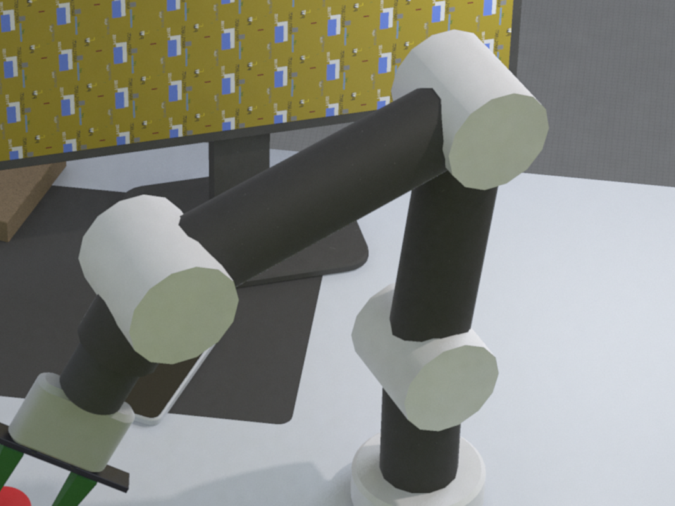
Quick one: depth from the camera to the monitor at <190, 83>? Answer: 8.7 ft
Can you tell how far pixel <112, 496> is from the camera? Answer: 8.1 ft
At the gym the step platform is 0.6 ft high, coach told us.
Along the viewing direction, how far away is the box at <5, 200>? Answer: 9.1 ft
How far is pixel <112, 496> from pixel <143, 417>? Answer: 0.3 ft
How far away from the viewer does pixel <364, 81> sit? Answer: 8.9 ft
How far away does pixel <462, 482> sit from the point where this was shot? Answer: 8.1 ft
